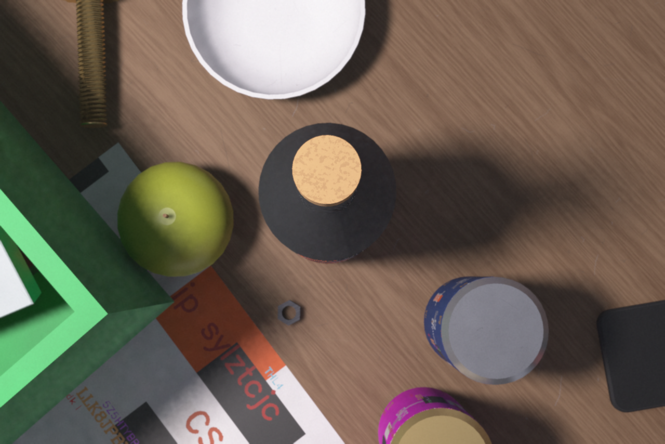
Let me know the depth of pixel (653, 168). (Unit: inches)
29 inches
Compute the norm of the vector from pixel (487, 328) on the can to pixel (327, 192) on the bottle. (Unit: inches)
8.5 inches
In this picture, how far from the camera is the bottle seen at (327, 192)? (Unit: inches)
17.1 inches
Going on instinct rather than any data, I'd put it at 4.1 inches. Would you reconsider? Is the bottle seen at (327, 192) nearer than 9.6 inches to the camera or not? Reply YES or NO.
NO
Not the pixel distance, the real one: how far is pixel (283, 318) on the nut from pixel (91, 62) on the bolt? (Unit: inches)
9 inches
